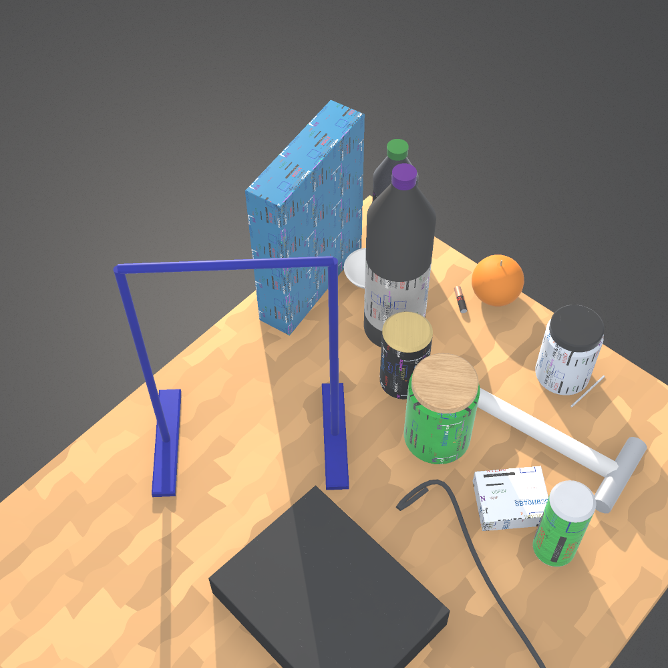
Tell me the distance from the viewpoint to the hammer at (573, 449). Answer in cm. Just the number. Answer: 131.4
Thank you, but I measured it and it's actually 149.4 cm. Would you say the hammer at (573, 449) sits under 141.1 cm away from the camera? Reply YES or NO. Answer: NO
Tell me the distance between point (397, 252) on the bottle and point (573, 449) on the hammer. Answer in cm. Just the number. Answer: 39.5
